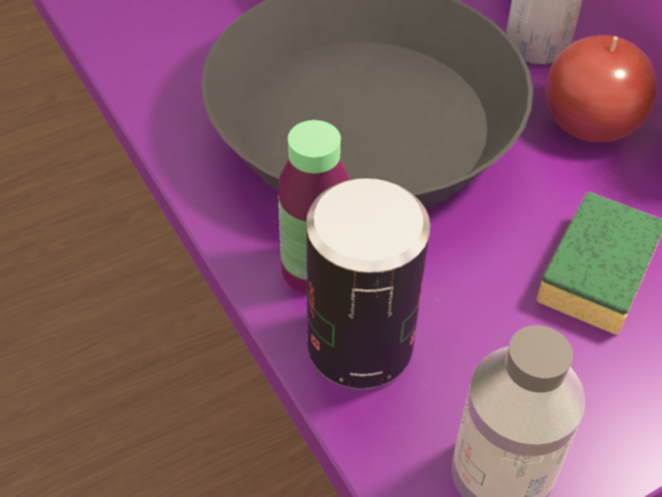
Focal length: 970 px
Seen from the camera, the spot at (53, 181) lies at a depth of 169 cm.
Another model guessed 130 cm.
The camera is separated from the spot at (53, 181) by 169 cm.
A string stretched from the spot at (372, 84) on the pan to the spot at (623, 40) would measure 19 cm.
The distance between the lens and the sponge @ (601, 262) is 62 cm.
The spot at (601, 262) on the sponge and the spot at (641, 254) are 3 cm apart.
